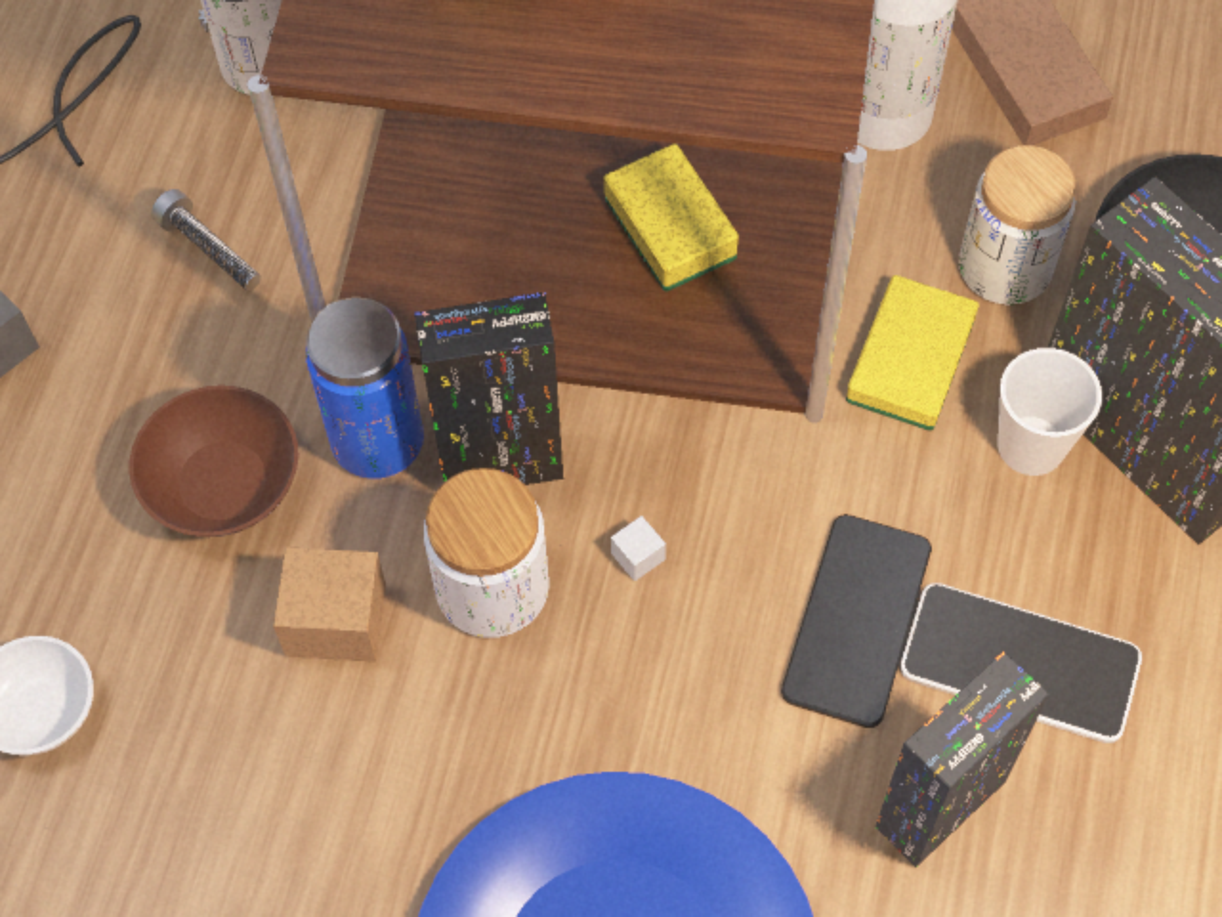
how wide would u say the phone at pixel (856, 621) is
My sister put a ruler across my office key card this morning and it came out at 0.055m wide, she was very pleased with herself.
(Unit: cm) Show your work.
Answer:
Depth ≈ 142.0 cm
Endpoints: (808, 606), (906, 635)
Apparent span = √((906 - 808)² + (635 - 606)²) = 102 px
Focal length ≈ 2080 px
Actual span = depth × apparent span / focal length = 142.0 × 102 / 2080 = 7.0 cm
